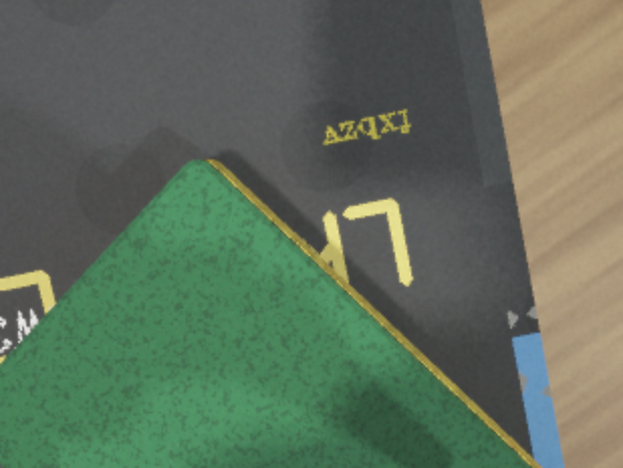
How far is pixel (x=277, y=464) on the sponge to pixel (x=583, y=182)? Roughly 87 mm.
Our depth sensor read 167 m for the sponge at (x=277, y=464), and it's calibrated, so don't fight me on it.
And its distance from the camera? 167 m can't be right. It looks like about 167 mm.
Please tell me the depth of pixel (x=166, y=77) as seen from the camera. Roughly 188 mm.
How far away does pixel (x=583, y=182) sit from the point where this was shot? Roughly 192 mm.
